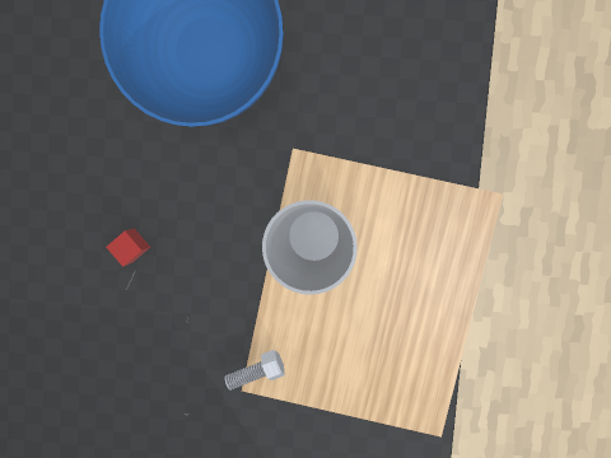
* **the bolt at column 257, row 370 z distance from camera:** 52.2 centimetres
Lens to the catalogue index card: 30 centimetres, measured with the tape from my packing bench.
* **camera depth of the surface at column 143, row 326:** 54.6 centimetres
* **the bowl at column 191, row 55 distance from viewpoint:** 51.3 centimetres
